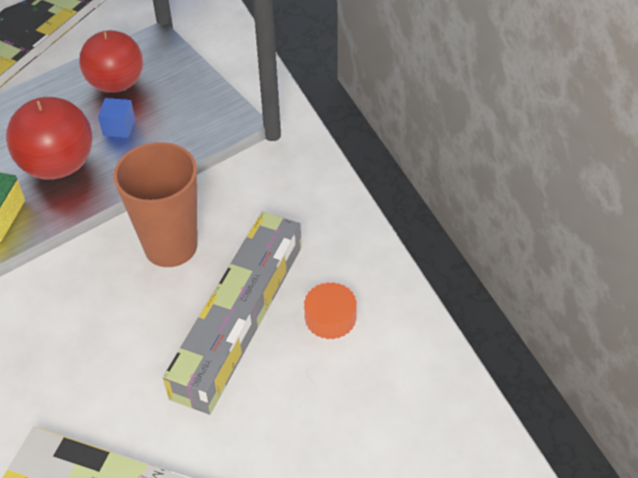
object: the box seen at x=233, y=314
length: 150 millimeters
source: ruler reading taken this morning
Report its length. 150 millimeters
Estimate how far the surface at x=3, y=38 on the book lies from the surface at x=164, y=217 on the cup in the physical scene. Roughly 313 millimeters
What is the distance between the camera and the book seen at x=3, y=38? Roughly 854 millimeters
